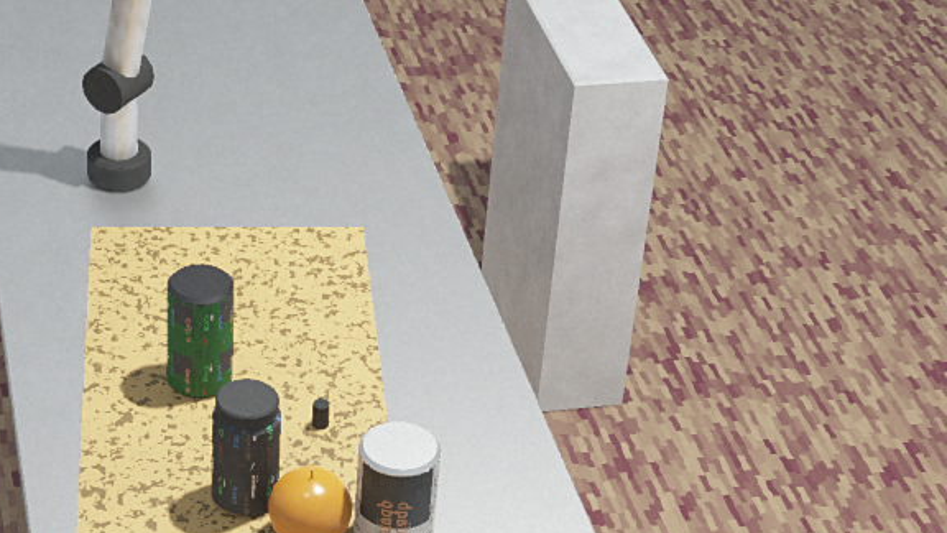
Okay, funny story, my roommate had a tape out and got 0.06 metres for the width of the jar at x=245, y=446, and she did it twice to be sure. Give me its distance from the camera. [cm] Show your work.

True span = 6.0 cm (given)
Edge pixels: (213, 445), (279, 447)
Span in pixels = √((279 − 213)² + (447 − 445)²) = 66 px
Focal length ≈ 2280 px
Distance = focal length × true span ÷ span in pixels = 2280 × 6.0 ÷ 66 = 207.3 cm
